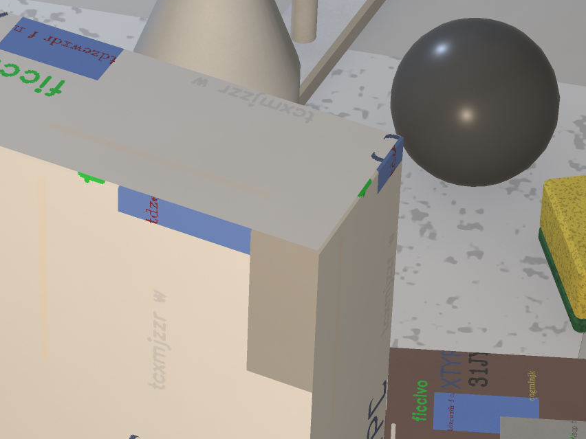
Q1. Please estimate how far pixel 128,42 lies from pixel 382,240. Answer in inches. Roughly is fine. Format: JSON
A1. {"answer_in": 15}

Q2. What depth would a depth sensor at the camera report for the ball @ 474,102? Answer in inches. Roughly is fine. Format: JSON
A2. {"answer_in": 54}

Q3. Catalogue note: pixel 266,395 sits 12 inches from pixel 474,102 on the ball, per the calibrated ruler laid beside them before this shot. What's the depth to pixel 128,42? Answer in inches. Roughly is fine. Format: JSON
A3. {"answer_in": 60}

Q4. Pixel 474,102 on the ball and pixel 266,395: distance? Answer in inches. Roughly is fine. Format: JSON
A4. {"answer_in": 12}

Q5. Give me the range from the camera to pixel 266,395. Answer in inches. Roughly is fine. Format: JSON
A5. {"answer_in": 44}

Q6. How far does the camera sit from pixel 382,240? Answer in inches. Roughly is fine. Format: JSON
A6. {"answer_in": 45}

